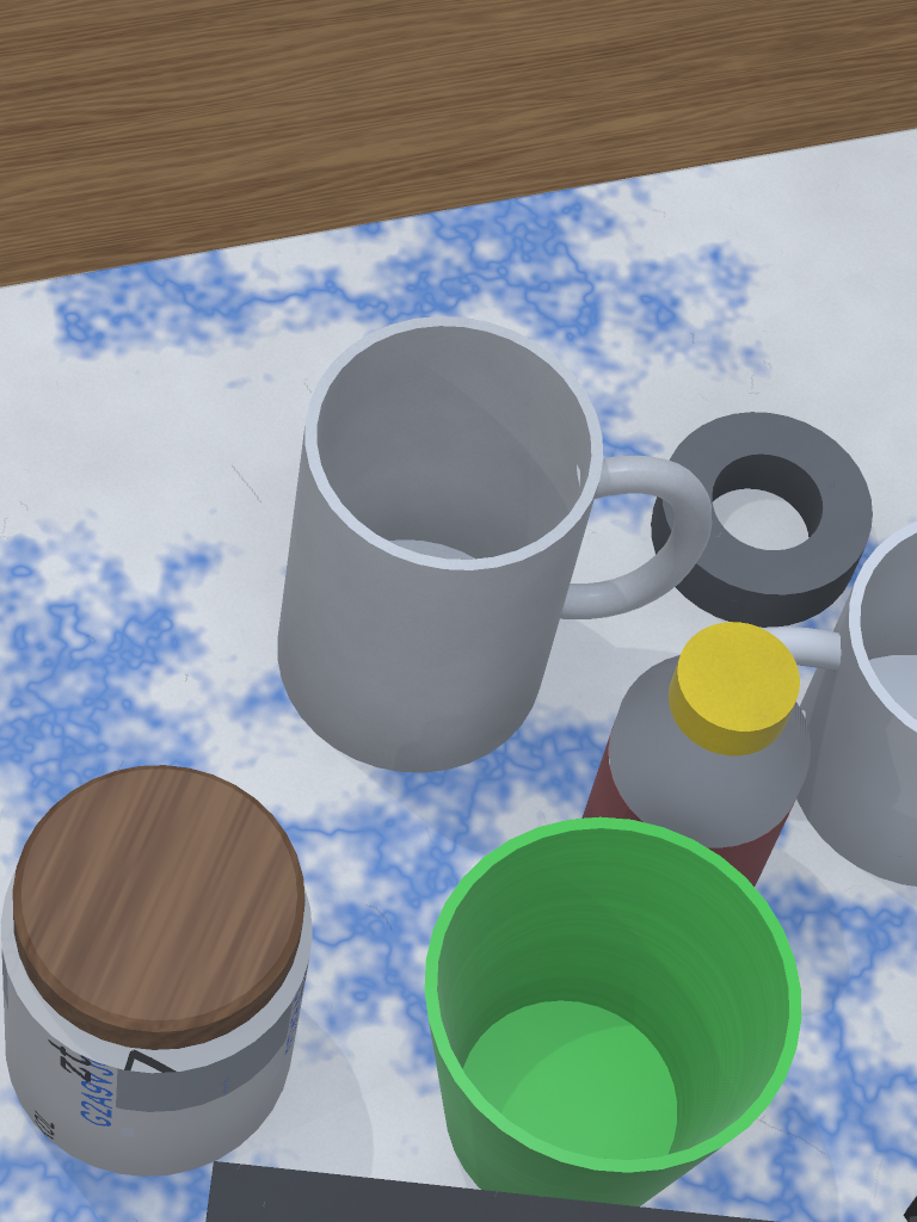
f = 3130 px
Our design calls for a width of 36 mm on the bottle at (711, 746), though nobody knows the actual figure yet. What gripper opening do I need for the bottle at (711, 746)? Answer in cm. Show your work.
Depth ~ 78.1 cm
Edges: (621, 703), (805, 775)
Size in pixels = sqrt((805 - 621)**2 + (775 - 703)**2) = 198 px
True size = depth * size in pixels / focal length = 78.1 * 198 / 3130 = 4.9 cm
